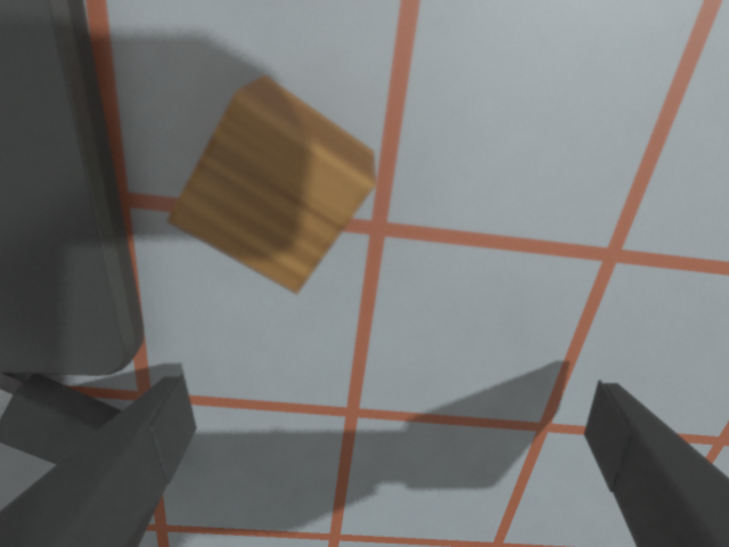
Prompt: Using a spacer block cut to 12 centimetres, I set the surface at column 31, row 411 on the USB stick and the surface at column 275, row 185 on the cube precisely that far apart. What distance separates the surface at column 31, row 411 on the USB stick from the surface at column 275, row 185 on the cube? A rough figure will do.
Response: 12 centimetres

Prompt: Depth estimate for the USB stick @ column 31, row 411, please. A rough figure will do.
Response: Roughly 15 centimetres

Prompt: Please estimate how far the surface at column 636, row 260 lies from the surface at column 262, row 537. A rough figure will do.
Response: Roughly 18 centimetres

